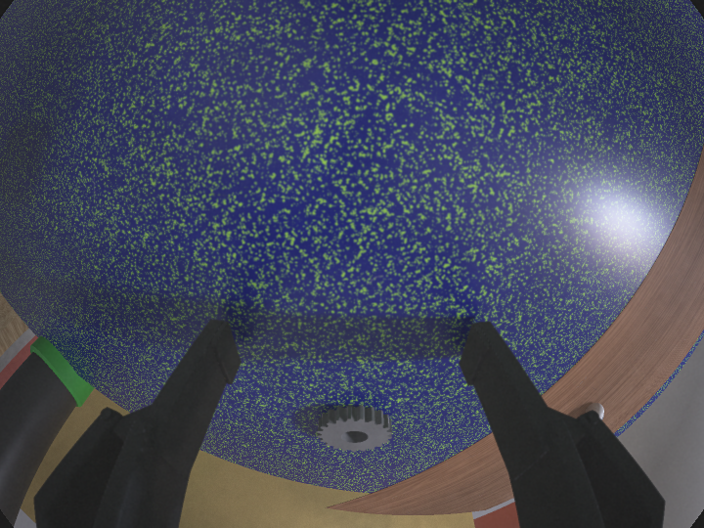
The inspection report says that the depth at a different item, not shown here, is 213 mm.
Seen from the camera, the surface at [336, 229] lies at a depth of 87 mm.
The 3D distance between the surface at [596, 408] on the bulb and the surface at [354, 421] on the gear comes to 215 mm.
